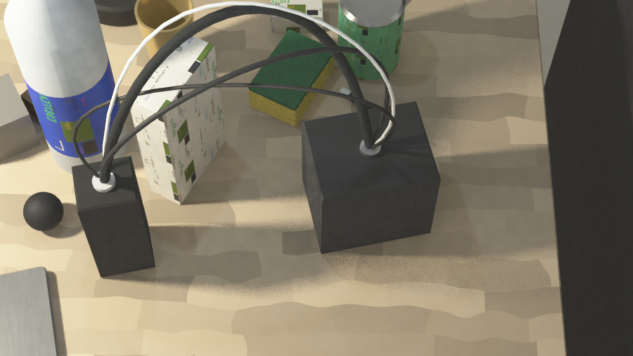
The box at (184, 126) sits 1.183 meters from the camera.
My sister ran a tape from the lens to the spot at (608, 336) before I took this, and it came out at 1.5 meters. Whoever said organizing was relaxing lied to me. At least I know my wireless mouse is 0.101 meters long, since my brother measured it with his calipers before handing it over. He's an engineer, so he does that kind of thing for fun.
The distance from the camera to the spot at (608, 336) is 1.5 meters.
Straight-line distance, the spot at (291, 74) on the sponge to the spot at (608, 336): 0.553 meters.
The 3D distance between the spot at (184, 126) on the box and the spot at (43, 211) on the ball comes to 0.18 meters.
